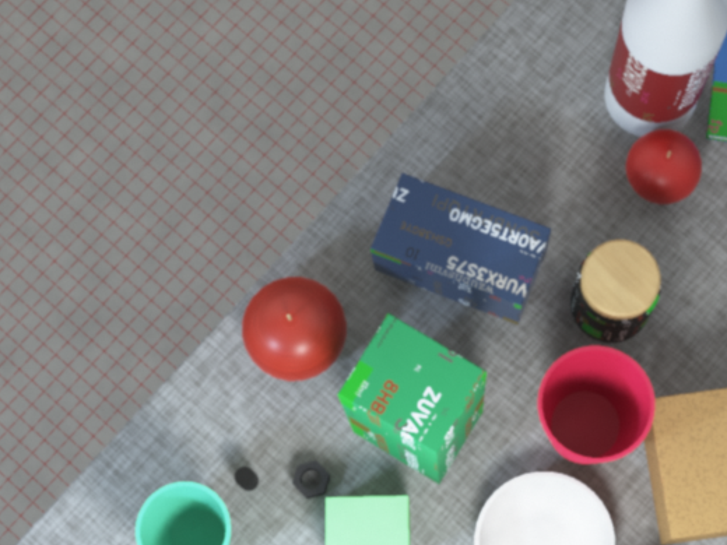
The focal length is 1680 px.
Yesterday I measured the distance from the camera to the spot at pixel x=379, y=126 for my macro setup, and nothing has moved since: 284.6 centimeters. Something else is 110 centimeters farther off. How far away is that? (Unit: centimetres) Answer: 394.6 centimeters
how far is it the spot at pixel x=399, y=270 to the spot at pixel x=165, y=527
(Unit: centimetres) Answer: 34.2 centimeters
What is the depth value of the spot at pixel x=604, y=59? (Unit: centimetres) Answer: 177.9 centimeters
